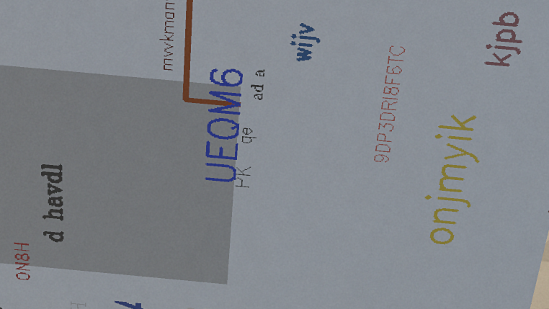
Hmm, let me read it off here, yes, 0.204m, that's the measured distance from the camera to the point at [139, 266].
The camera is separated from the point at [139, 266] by 0.204m.
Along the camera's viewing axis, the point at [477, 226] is 0.196m out.
